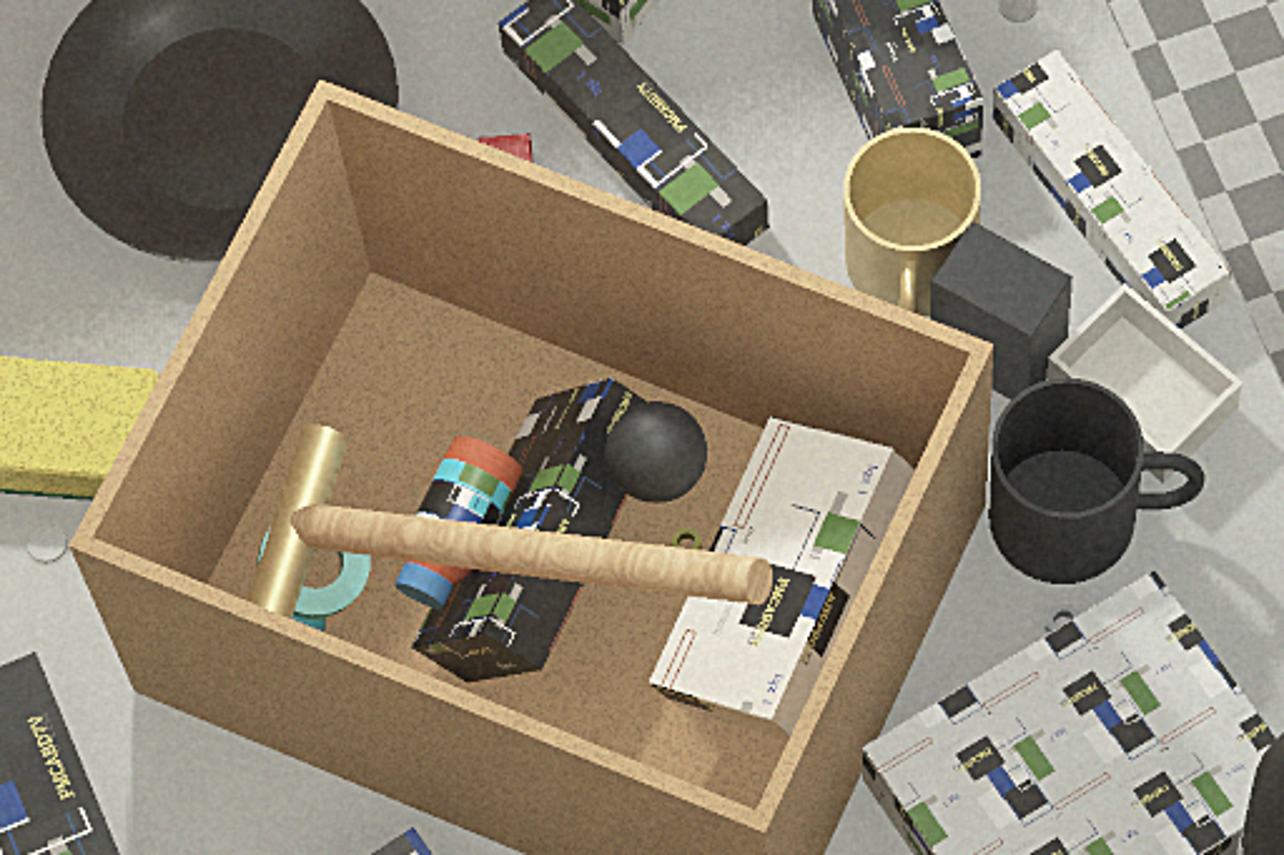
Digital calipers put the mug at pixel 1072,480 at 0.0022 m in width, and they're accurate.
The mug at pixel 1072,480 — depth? Somewhere near 2.7 m.
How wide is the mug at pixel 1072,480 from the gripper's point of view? I think there's been a mix-up: it looks like 0.1 m, not 0.0022 m.
